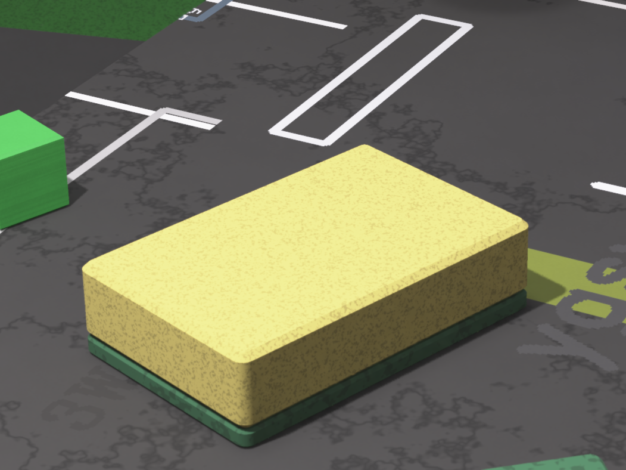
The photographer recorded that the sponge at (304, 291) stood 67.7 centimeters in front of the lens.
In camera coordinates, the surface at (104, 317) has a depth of 69.4 centimeters.
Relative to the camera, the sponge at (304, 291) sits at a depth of 67.7 centimeters.
